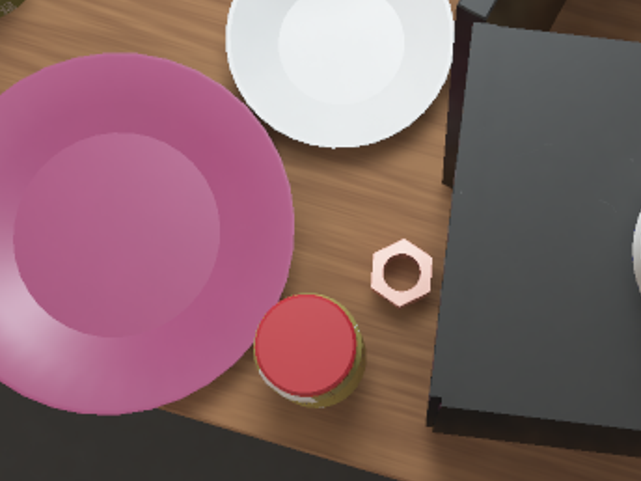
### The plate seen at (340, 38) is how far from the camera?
1.05 m

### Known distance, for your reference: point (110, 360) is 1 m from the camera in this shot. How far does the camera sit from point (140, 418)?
1.72 m

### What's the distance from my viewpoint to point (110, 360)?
1 m

